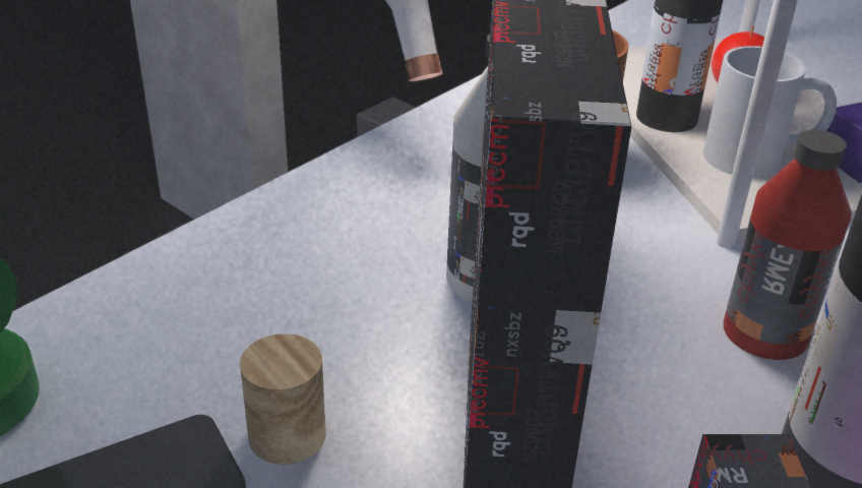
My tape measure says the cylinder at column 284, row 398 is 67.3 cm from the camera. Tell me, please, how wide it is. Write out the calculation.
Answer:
Depth = 67.3 cm (from the question)
Endpoints: (244, 402), (324, 395)
Size in pixels = √((324 - 244)² + (402 - 395)²) = 80 px
Focal length ≈ 1000 px
True size = depth × size in pixels / focal length = 67.3 × 80 / 1000 = 5.4 cm
